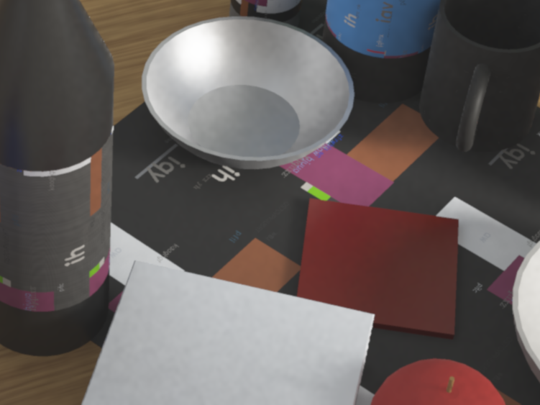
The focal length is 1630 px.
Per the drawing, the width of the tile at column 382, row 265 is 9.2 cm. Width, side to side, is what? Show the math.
Real span ≈ 9.2 cm (your figure)
No estimate is needed, so the answer is 9.2 cm.
